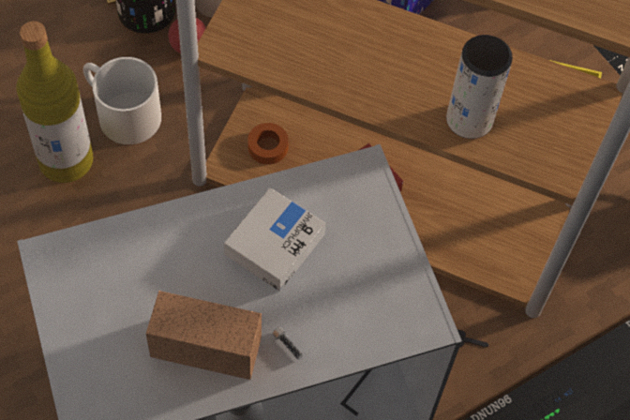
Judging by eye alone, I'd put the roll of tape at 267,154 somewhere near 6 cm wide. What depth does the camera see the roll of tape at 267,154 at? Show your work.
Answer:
Actual size ≈ 5.5 cm
Opposite edges: (247, 143), (288, 143)
Size in the image = 288 - 247 = 41 px
Focal length ≈ 1260 px
Depth = focal length · actual size / size in the image = 1260 · 5.5 / 41 = 169.0 cm
